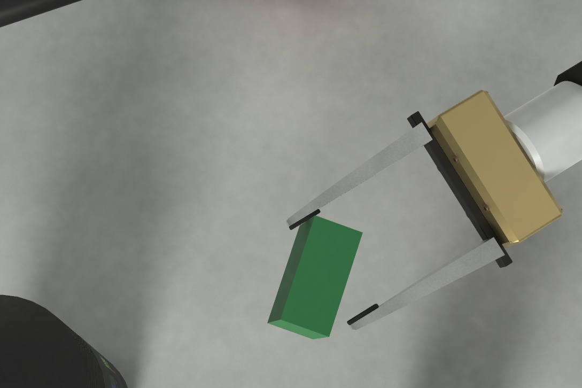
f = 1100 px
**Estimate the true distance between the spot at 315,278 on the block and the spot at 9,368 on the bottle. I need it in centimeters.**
20.9 centimeters.

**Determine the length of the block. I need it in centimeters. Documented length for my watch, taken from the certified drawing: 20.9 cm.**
6.8 centimeters.

